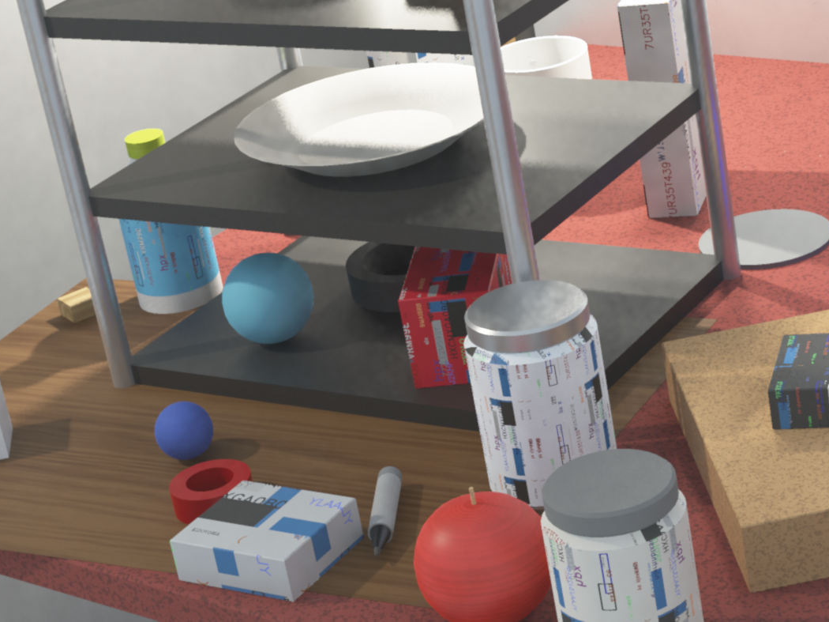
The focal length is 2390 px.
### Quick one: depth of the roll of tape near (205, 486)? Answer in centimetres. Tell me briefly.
That's 158 cm.

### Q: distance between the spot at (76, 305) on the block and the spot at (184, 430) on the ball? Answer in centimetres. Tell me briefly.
Around 31 cm.

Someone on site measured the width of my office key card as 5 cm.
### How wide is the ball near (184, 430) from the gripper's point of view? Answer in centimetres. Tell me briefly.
My estimate is 4 cm.

